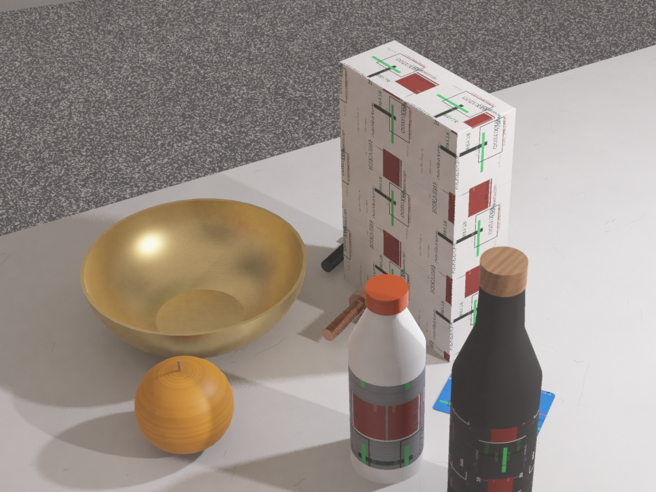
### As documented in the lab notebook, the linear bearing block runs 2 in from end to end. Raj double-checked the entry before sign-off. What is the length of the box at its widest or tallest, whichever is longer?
9.6 in

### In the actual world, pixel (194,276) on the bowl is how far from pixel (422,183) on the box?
10.4 in

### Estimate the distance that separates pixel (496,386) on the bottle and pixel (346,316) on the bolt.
11.3 in

